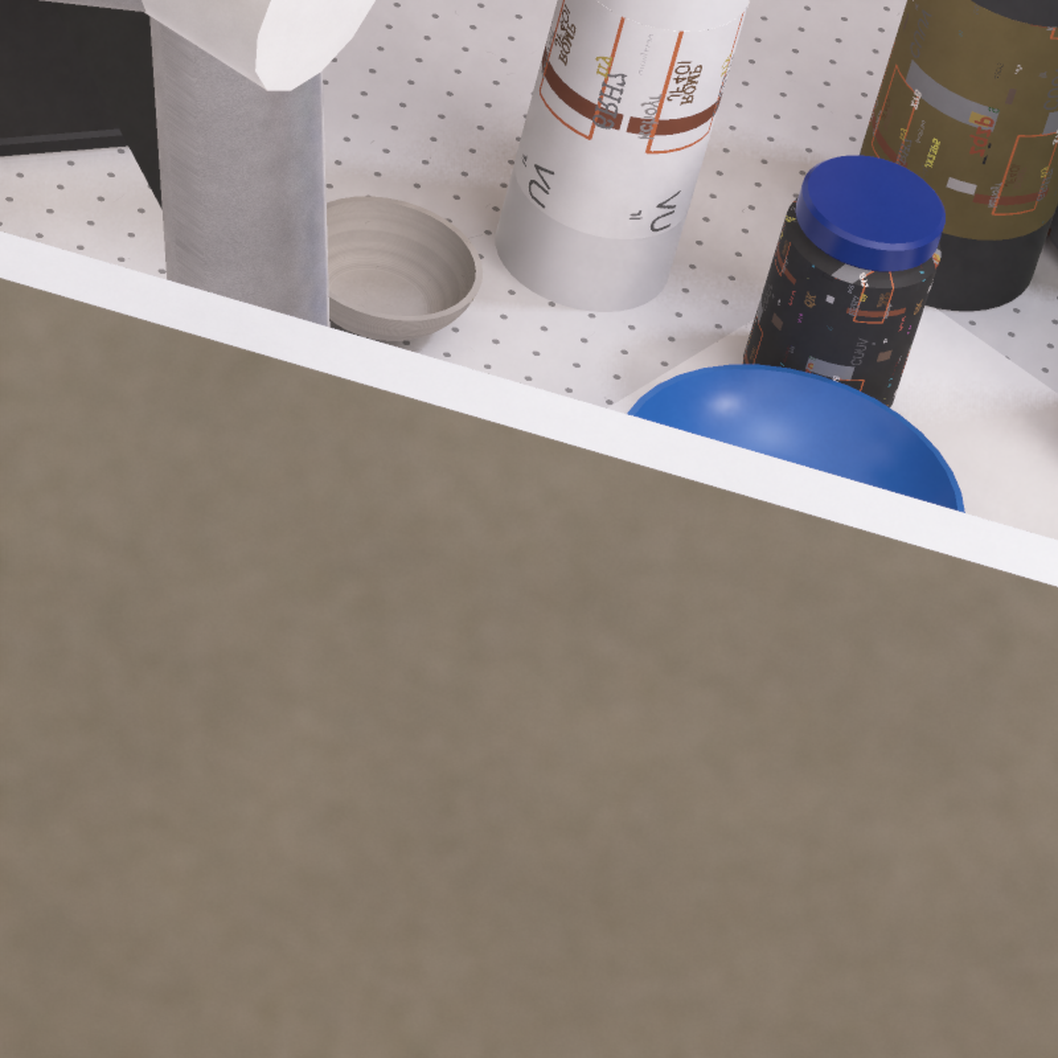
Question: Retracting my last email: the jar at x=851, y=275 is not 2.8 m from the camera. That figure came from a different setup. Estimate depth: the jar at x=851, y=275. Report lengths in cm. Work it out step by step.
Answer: Physical size ≈ 6.6 cm
Endpoints: (775, 250), (928, 296)
Size in pixels = √((928 - 775)² + (296 - 250)²) = 160 px
Focal length ≈ 6180 px
Distance from the camera = focal length × physical size / size in pixels = 6180 × 6.6 / 160 = 254.9 cm
